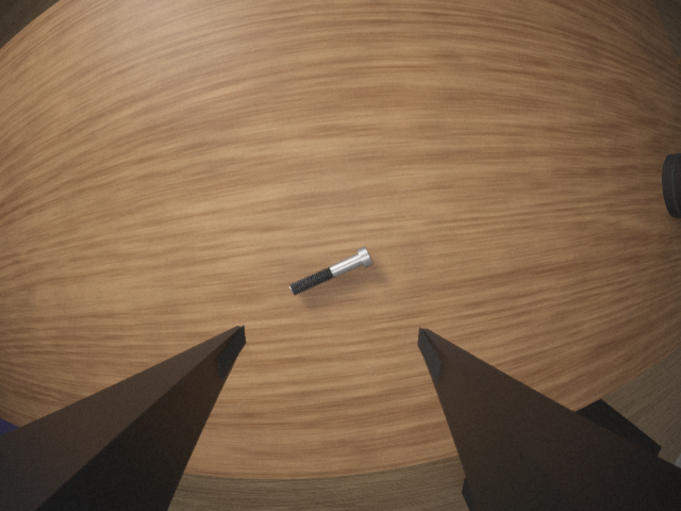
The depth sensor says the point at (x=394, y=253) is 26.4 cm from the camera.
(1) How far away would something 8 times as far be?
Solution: It works out to 211.2 cm.
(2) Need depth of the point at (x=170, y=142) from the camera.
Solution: The range from the camera to the point at (x=170, y=142) is 24.1 cm.
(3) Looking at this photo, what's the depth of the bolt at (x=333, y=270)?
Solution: The camera is separated from the bolt at (x=333, y=270) by 25 cm.
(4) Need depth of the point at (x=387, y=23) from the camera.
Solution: Relative to the camera, the point at (x=387, y=23) sits at a depth of 23 cm.
